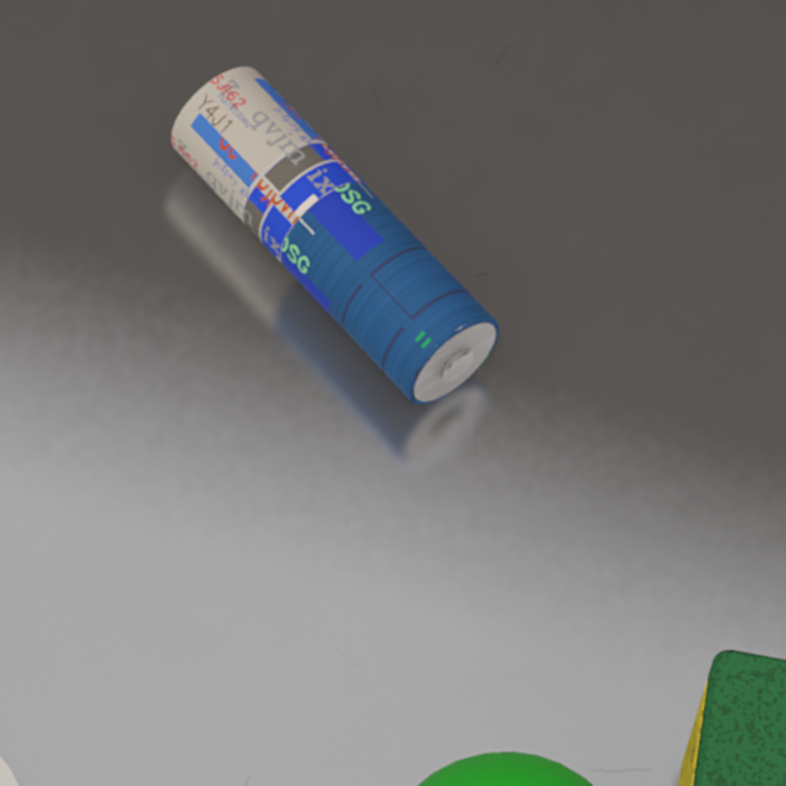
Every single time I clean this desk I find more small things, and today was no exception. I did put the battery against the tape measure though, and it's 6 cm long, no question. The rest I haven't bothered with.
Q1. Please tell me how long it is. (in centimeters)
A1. 6 centimetres

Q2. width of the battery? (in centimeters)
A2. 1.7 centimetres

